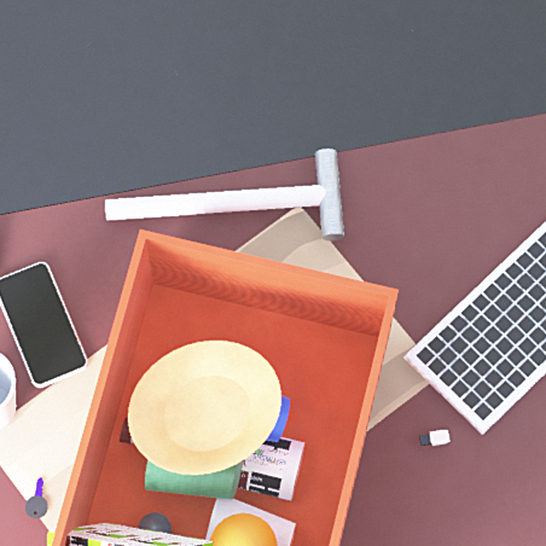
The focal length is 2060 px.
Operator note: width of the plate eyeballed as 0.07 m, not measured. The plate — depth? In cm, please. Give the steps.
True size ~ 17.4 cm
Opposite edges: (134, 442), (275, 372)
Size in the image = sqrt((275 - 134)**2 + (442 - 372)**2) = 157 px
Depth = focal length * true size / size in the image = 2060 * 17.4 / 157 = 228.3 cm
